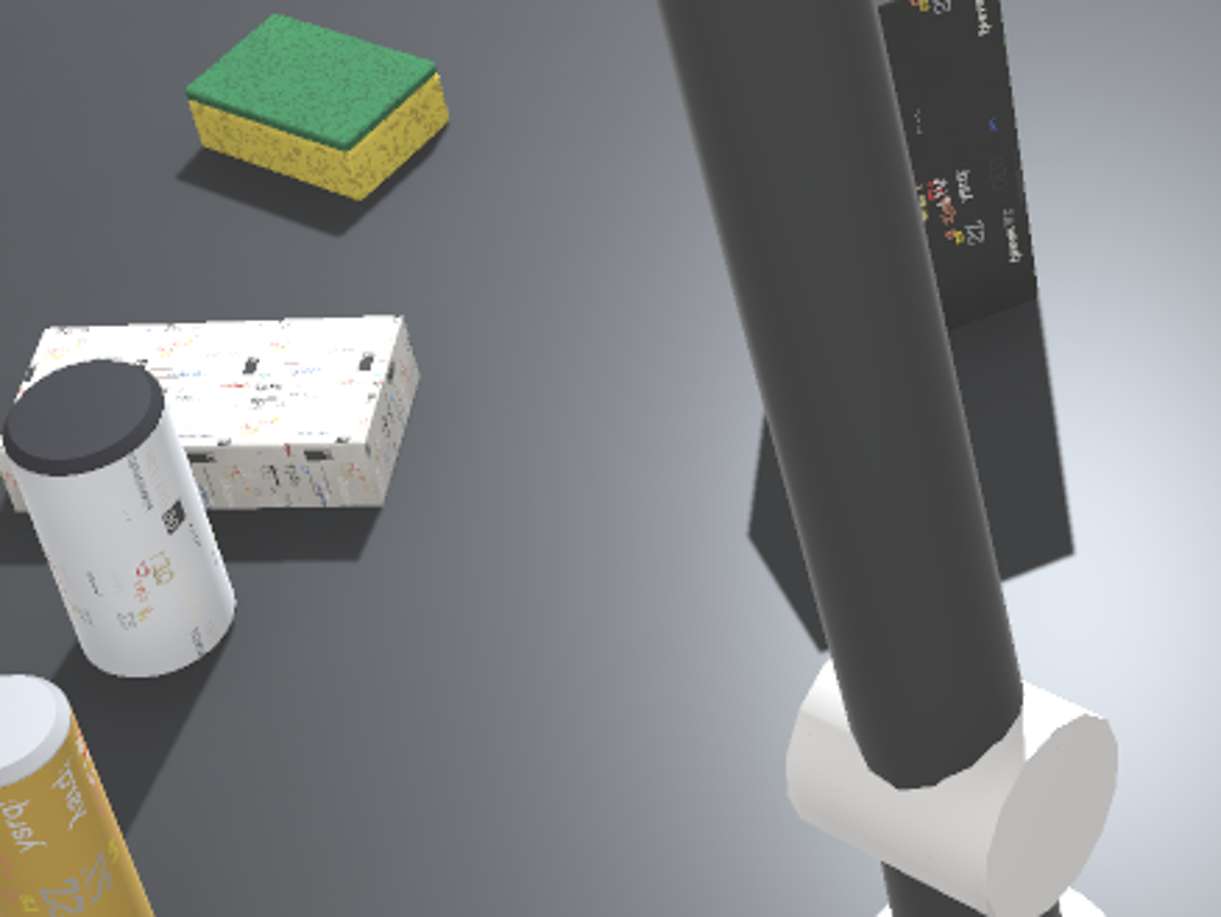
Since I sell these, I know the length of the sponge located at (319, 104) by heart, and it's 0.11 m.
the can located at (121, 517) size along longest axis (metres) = 0.13
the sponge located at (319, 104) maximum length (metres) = 0.11
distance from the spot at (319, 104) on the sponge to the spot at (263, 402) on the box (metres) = 0.2
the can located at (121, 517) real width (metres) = 0.06
